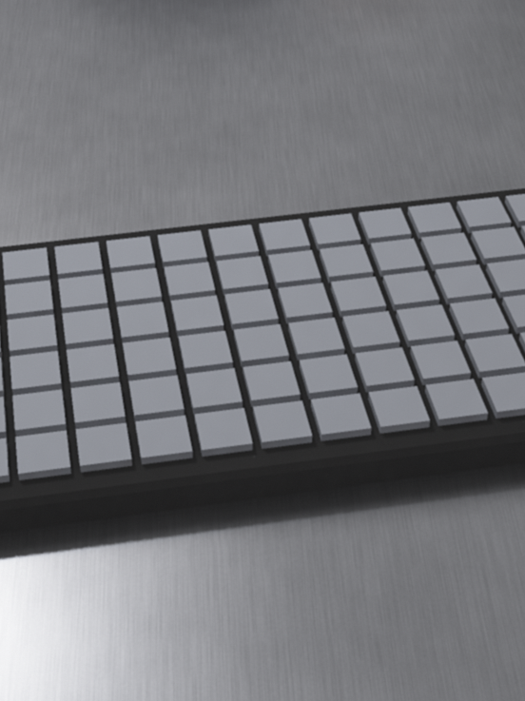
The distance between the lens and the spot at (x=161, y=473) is 431 millimeters.
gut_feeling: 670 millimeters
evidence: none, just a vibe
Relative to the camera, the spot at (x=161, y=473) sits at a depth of 431 millimeters.
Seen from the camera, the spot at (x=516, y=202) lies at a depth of 530 millimeters.
